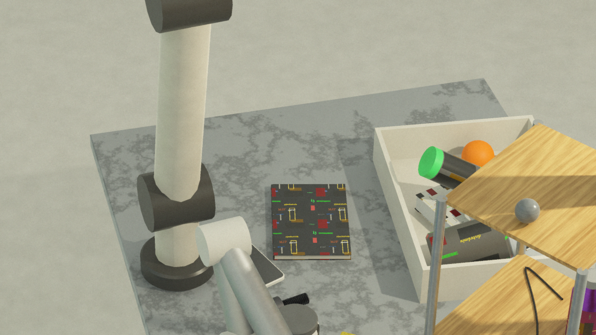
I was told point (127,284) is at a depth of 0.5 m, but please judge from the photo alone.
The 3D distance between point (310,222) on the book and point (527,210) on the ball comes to 0.8 m.
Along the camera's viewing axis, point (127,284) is 4 m out.
